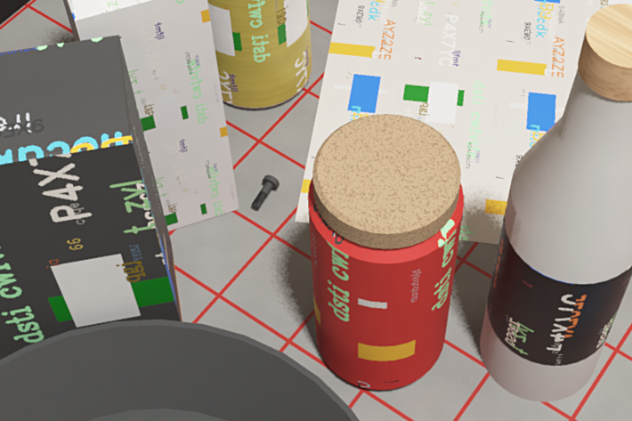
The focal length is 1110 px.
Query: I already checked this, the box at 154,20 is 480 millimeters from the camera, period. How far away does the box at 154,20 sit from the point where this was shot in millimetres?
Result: 480 millimeters.
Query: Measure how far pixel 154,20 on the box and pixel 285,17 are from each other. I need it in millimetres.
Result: 129 millimeters.
